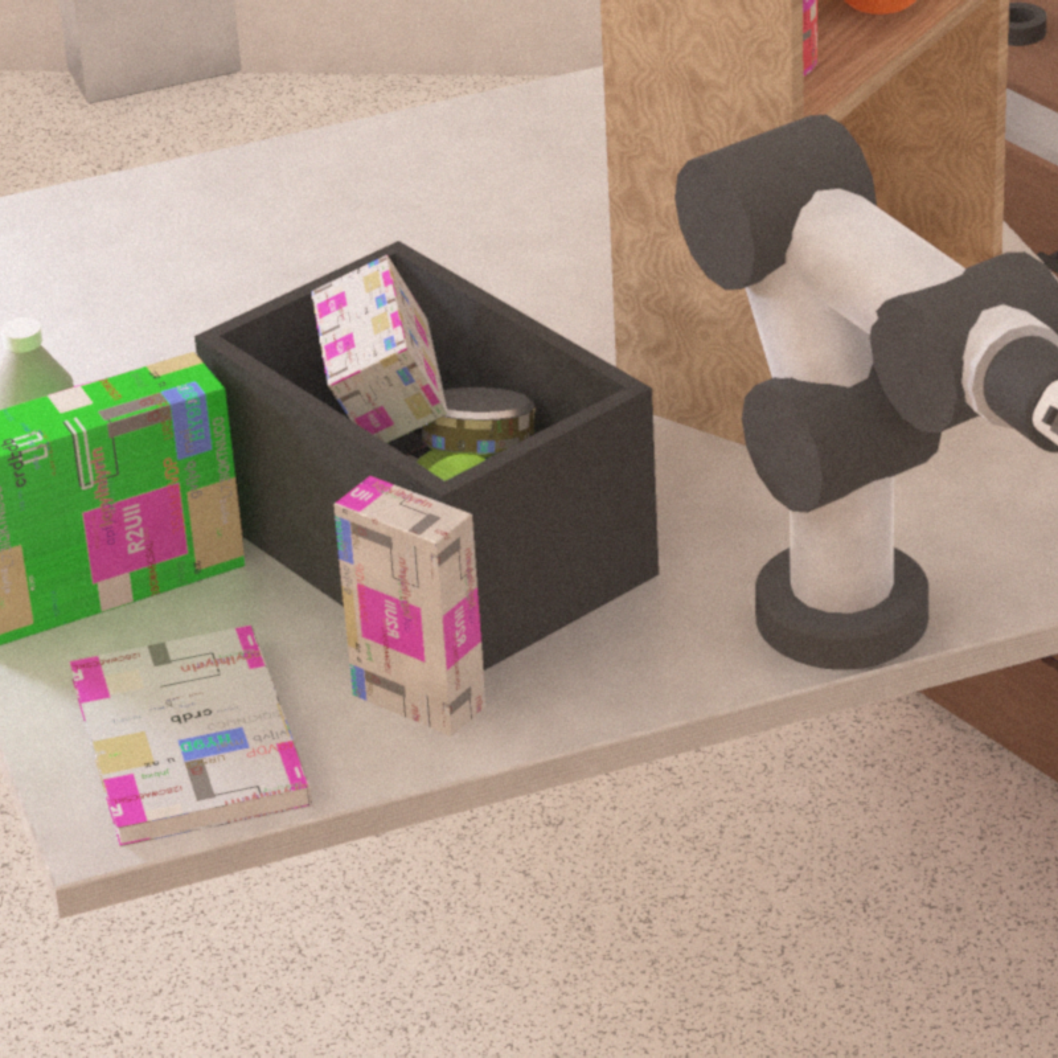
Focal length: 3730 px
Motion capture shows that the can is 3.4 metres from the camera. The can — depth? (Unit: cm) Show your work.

Depth = 340.0 cm (as stated)
So the depth is 340.0 cm.
